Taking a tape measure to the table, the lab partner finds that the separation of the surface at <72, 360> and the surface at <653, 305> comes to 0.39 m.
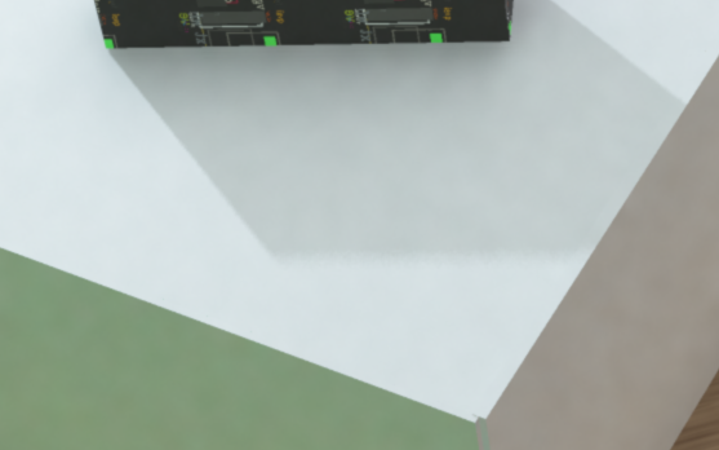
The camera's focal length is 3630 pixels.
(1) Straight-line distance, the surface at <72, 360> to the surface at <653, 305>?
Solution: 0.39 m
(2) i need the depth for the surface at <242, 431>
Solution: 2.38 m
